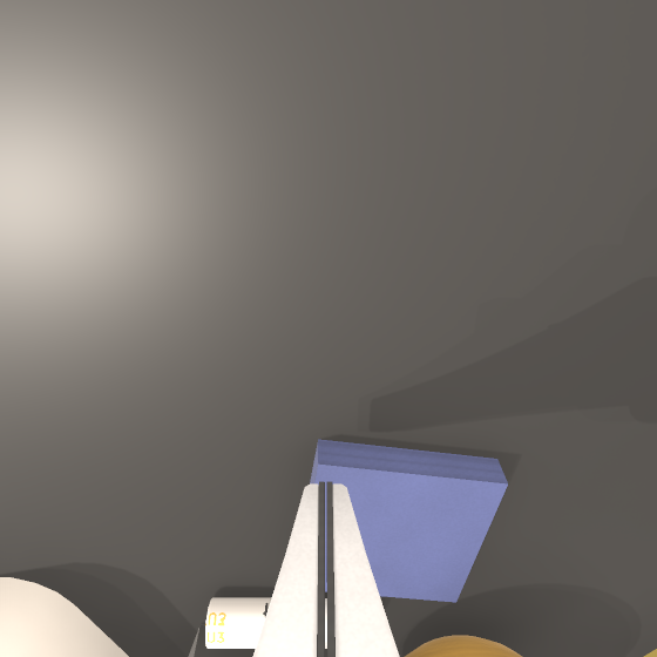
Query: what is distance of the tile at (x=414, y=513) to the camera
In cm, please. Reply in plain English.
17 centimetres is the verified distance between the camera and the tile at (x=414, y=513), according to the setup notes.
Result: The camera is separated from the tile at (x=414, y=513) by 17 centimetres.
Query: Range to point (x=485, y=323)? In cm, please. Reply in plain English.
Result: The camera depth at point (x=485, y=323) is 14.9 centimetres.
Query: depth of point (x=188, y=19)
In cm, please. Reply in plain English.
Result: Point (x=188, y=19) sits 11.2 centimetres from the camera.
